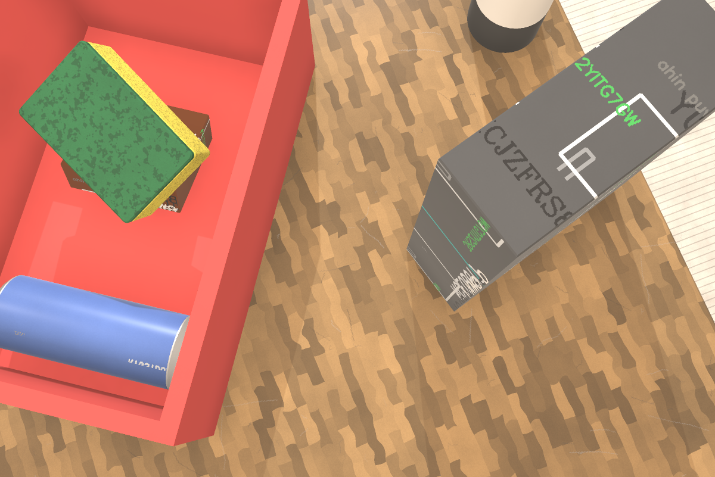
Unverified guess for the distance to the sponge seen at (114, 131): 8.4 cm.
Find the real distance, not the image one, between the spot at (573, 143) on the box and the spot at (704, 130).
131.1 cm

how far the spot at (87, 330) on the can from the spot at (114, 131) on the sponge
13.4 cm

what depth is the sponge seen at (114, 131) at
46.6 cm

